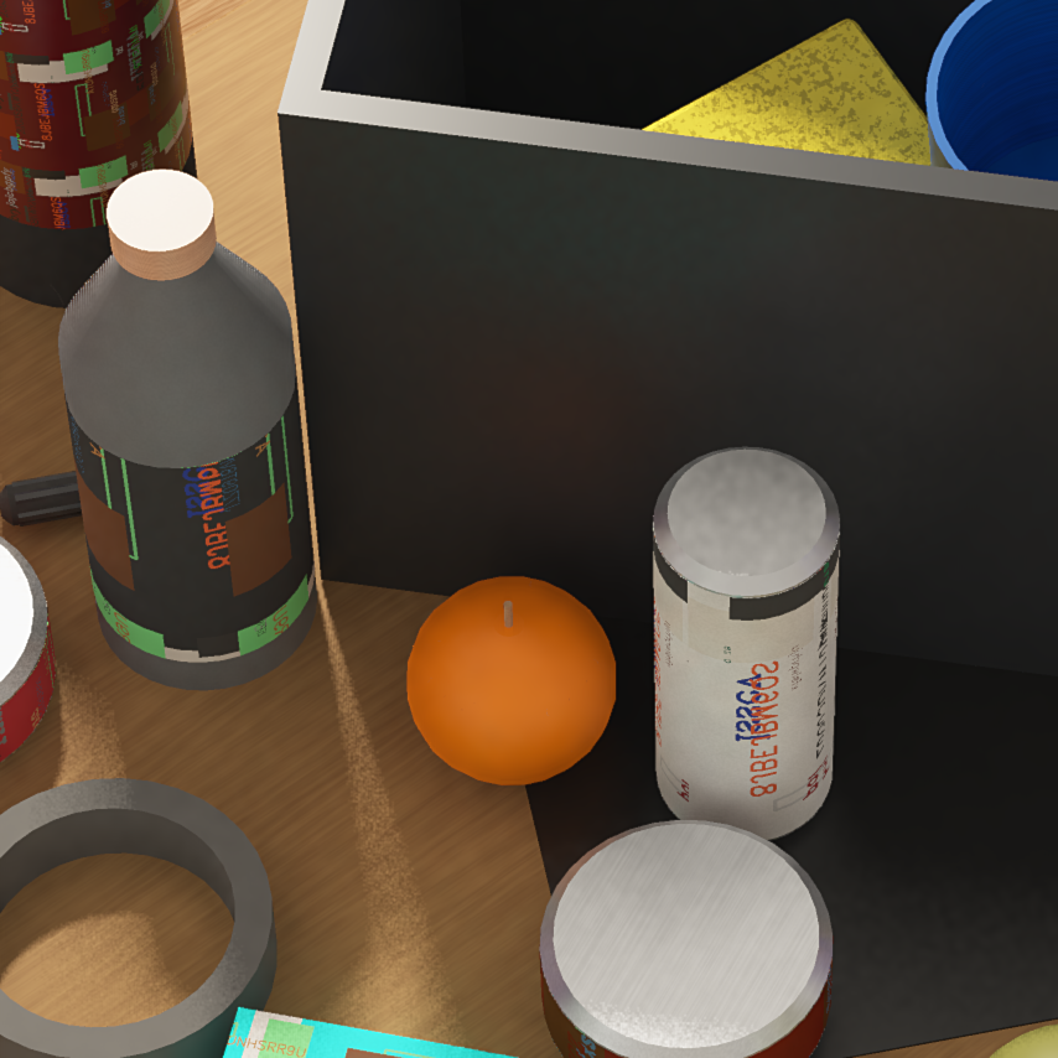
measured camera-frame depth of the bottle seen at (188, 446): 1.63 metres
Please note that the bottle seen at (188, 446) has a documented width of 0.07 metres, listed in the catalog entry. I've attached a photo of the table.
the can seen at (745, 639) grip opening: 0.05 metres
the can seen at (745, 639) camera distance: 1.68 metres
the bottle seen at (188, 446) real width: 0.07 metres
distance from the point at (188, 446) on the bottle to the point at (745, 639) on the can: 0.18 metres
